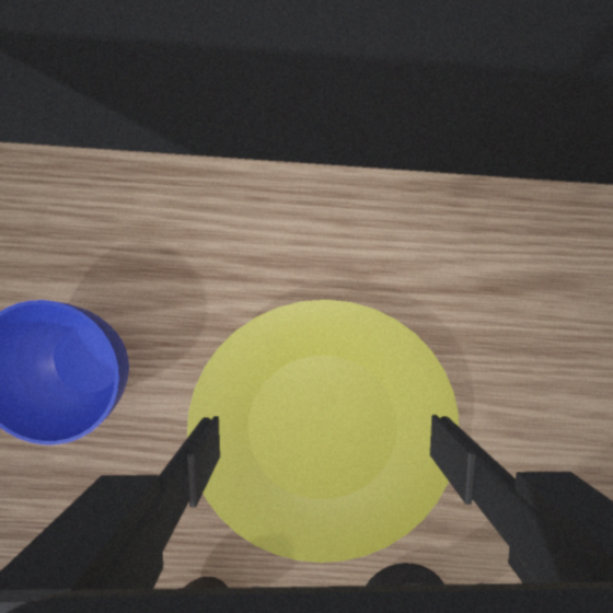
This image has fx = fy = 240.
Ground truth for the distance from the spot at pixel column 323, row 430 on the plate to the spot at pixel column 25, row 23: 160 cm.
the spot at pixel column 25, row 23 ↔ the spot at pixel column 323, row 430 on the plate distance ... 160 cm.
